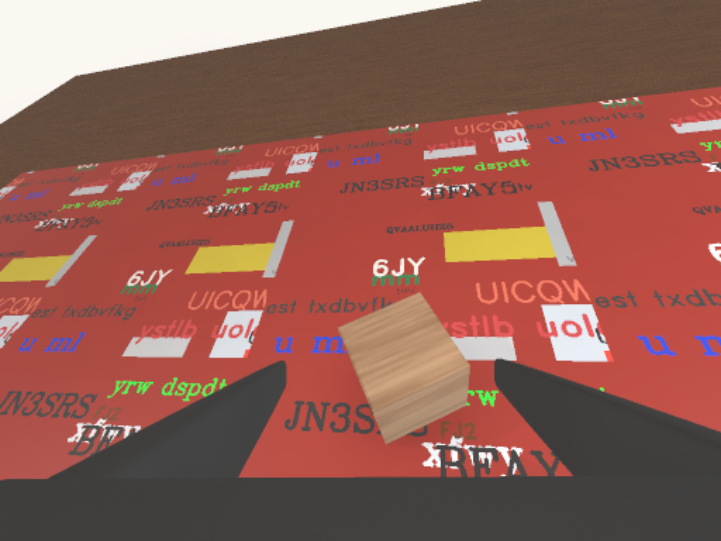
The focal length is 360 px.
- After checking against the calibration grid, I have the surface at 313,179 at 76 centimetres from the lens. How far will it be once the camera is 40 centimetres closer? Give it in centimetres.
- 36 centimetres
